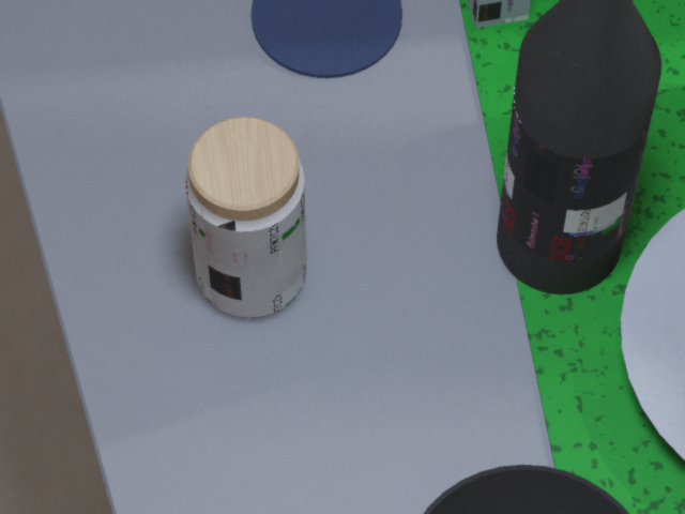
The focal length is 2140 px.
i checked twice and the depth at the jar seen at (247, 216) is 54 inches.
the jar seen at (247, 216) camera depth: 54 inches
